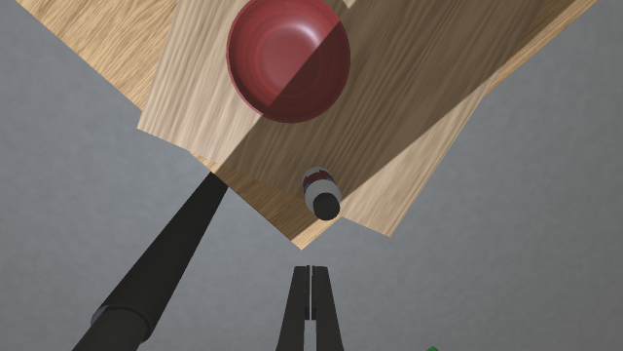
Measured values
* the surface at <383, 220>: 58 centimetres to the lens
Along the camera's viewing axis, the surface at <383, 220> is 58 centimetres out.
